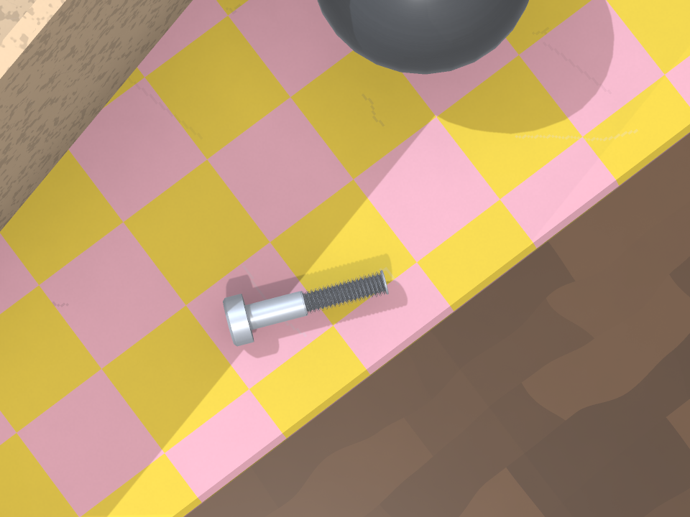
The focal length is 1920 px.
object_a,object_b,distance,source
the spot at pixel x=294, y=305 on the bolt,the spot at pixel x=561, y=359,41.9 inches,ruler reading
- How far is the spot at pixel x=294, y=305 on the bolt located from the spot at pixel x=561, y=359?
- 41.9 inches
